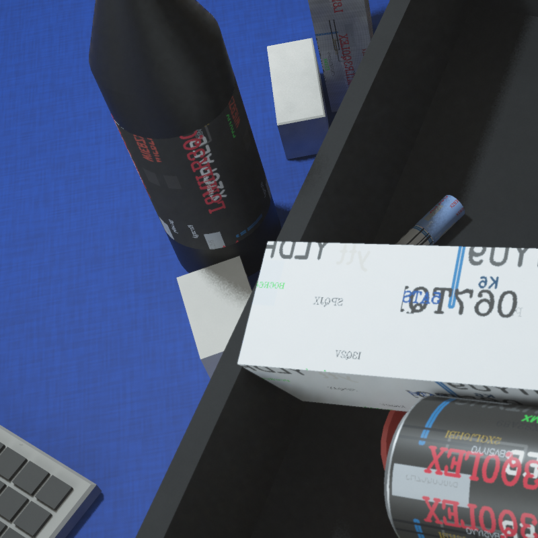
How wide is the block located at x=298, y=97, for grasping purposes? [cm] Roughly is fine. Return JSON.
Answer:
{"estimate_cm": 4}
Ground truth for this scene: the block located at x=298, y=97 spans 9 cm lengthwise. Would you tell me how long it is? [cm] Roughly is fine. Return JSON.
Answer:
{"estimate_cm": 9}
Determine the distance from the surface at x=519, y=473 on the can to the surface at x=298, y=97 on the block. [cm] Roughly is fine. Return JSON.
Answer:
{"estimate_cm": 40}
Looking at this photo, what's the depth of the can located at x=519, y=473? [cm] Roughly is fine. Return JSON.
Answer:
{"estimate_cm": 47}
